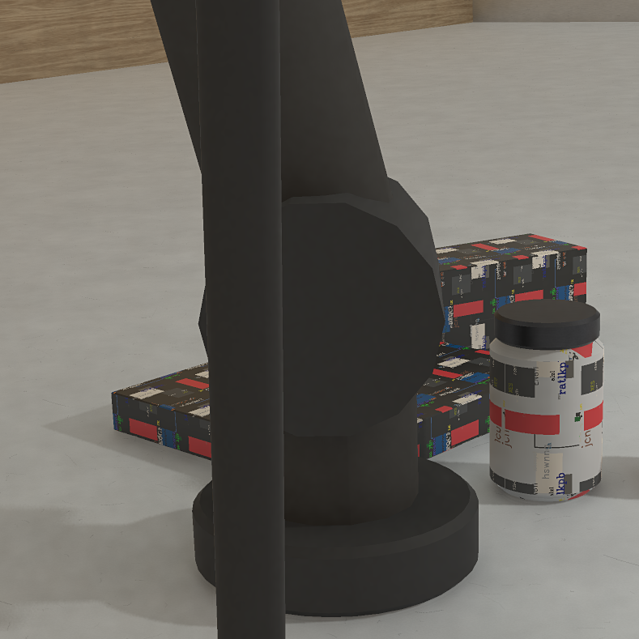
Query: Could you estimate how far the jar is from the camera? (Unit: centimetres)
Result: 77.3 centimeters
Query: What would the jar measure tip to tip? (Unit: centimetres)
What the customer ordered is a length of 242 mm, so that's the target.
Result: 11.2 centimeters
